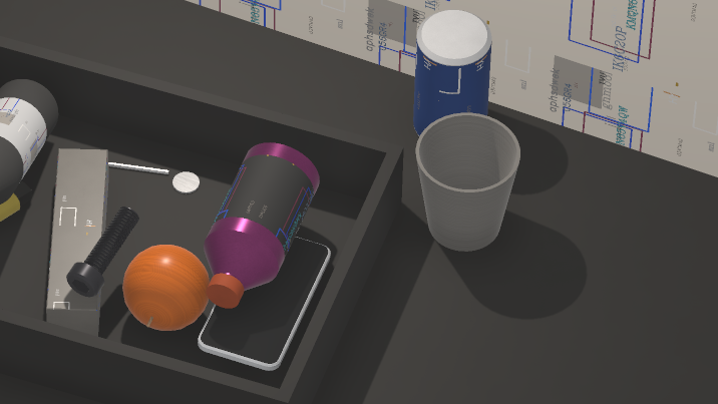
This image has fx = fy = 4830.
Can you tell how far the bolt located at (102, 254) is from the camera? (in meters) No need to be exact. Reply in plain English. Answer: 4.1 metres from the camera.
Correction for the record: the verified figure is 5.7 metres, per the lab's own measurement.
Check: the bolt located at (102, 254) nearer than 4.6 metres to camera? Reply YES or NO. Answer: NO
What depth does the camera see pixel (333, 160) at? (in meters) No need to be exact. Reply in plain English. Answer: The depth is 5.8 metres.
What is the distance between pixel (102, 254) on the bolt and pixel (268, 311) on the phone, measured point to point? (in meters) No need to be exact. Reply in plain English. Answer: It comes to 0.2 metres.
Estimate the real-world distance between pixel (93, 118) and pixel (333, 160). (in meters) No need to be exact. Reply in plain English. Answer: It comes to 0.3 metres.
